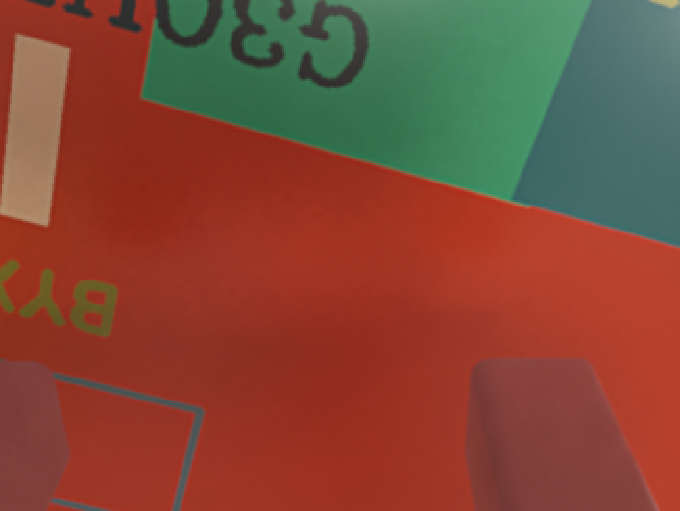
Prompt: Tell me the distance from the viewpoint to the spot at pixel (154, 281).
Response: Its depth is about 119 millimetres.

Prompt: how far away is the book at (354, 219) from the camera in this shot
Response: That's 114 millimetres.

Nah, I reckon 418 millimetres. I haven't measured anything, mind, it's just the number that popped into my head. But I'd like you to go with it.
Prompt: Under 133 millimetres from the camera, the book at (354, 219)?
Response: yes

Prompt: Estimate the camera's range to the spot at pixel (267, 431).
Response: Close to 130 millimetres.

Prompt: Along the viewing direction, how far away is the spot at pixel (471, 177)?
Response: The depth is 111 millimetres.

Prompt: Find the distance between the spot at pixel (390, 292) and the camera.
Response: 119 millimetres from the camera.

